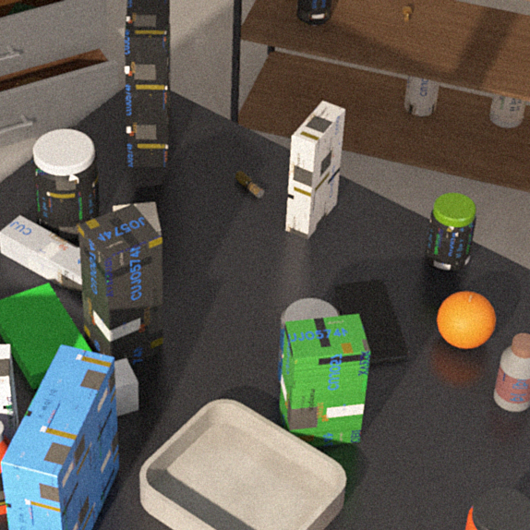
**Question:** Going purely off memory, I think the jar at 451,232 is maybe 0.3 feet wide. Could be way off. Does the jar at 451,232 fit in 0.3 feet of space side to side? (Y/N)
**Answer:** Y

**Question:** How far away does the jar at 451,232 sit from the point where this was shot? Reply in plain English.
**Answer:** 7 feet from the camera.

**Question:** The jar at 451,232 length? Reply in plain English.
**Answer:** Looks like 0.3 feet.

